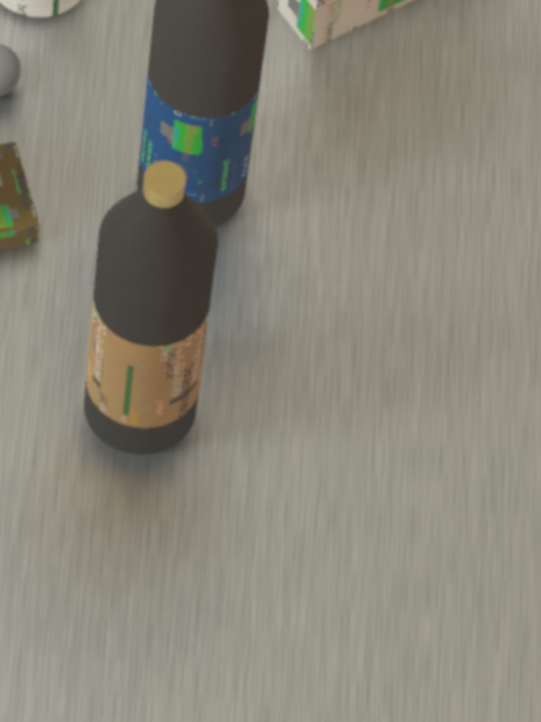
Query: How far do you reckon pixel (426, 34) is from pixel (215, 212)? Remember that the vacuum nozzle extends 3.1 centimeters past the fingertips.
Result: 27 centimeters.
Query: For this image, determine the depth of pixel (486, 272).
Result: 347 centimeters.
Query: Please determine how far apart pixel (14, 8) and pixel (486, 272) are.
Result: 45 centimeters.
